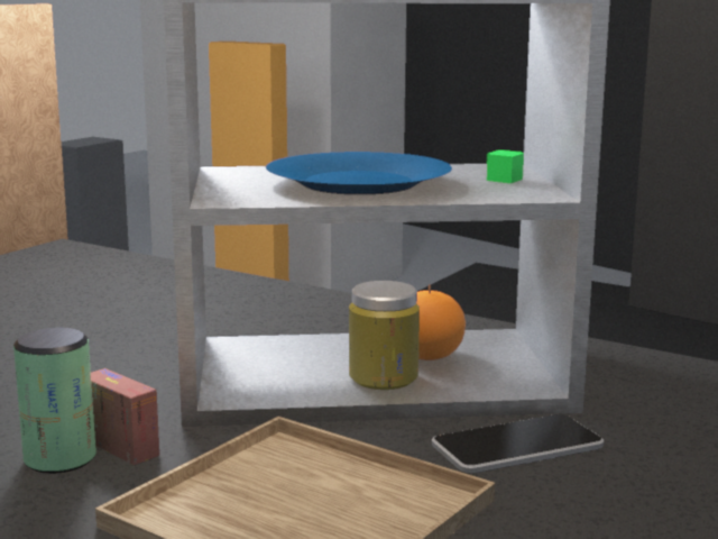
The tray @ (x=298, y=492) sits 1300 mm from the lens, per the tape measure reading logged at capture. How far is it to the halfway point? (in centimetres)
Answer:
65
